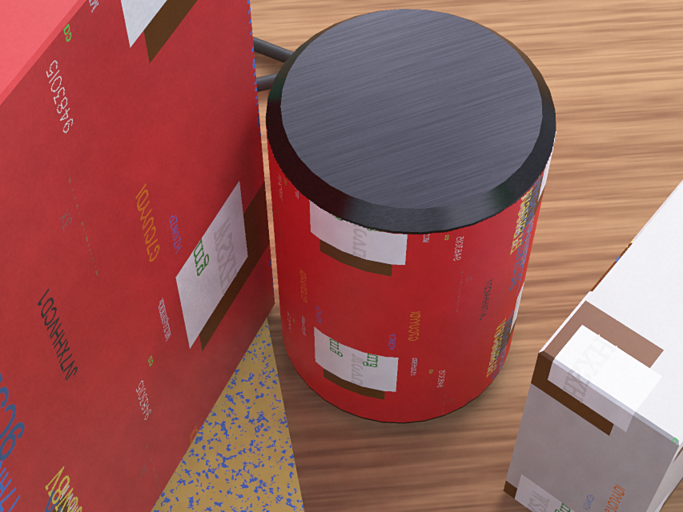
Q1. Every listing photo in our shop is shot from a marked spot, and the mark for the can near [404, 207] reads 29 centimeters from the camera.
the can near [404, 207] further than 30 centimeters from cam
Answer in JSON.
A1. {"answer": false}

